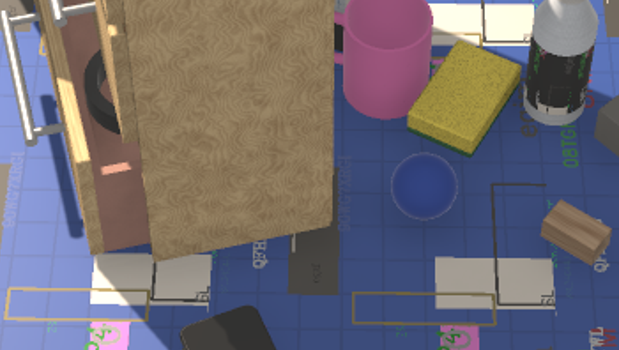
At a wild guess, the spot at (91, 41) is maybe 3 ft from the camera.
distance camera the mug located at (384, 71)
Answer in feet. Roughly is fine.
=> 6 ft
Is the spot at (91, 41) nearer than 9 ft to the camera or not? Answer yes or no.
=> yes
